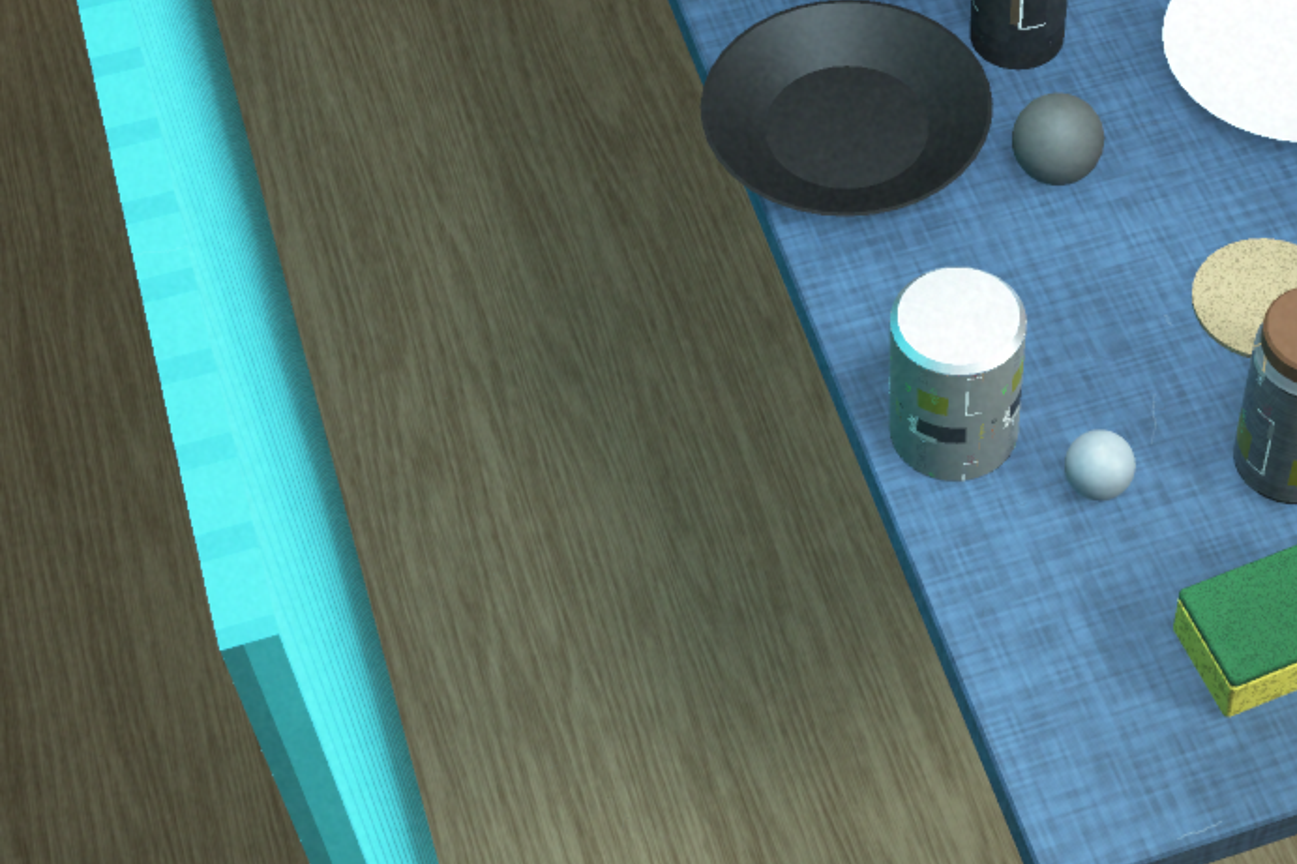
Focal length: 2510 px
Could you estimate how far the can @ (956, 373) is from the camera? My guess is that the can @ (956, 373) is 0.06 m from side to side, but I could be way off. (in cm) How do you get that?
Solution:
Real span ≈ 7.1 cm
Endpoints: (892, 372), (1023, 375)
Span in the image = √((1023 - 892)² + (375 - 372)²) = 131 px
Distance from the camera = focal length · real span / span in the image = 2510 · 7.1 / 131 = 136.0 cm
